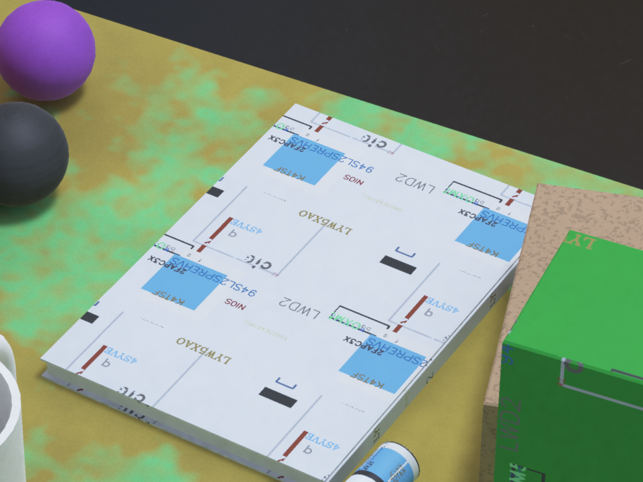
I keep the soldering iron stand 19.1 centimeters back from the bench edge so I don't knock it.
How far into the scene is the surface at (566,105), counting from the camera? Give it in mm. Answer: About 2472 mm.
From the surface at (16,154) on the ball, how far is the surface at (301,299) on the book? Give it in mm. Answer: About 131 mm.
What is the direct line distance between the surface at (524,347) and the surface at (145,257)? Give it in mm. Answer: About 322 mm.
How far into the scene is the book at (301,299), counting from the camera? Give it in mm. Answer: About 1301 mm.
